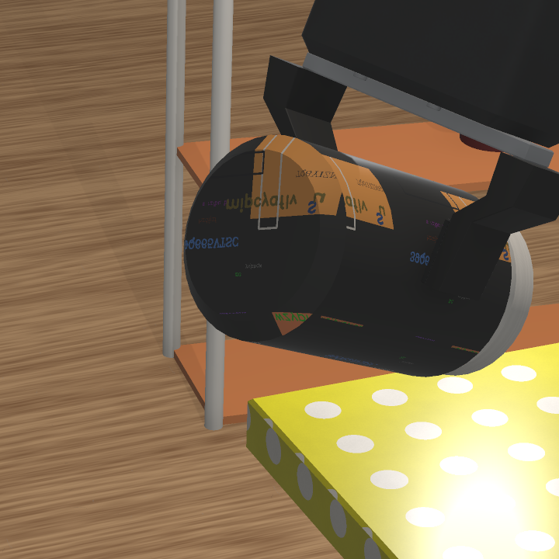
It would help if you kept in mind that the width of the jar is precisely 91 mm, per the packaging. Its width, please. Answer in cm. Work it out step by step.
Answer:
Physical span: about 9.1 cm, as given
So the width is 9.1 cm.
